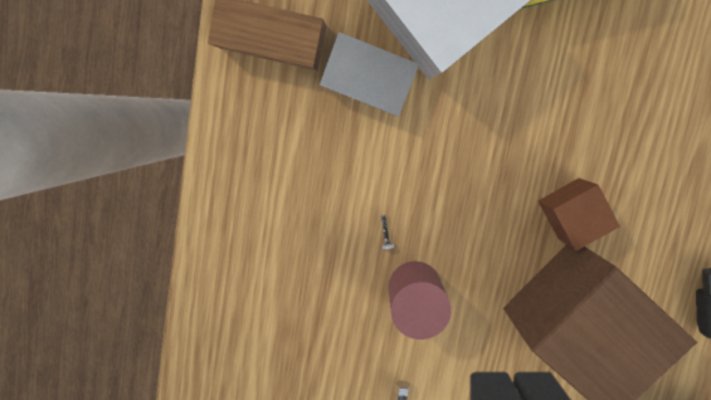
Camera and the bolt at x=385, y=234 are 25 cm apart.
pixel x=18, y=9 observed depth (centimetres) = 91.6
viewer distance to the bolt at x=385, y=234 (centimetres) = 25
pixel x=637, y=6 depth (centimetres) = 23.3
